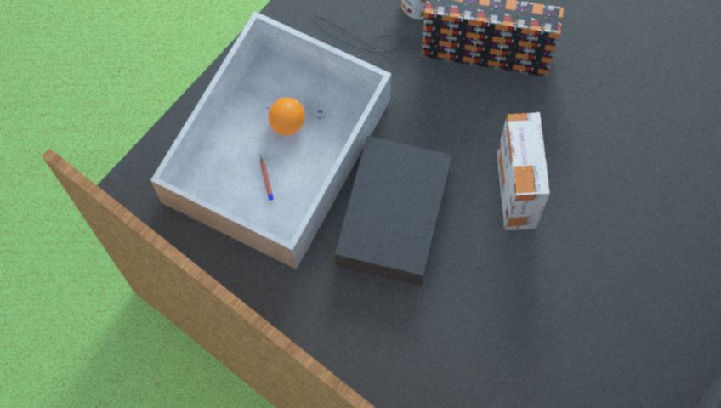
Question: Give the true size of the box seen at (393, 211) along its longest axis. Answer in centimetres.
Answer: 26 centimetres

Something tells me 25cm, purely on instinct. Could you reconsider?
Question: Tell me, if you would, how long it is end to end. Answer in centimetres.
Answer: 26 centimetres

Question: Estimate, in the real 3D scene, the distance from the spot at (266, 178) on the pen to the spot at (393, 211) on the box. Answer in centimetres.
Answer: 27 centimetres

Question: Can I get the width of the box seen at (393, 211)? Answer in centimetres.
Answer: 17 centimetres

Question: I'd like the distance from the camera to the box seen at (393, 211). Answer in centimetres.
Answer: 226 centimetres

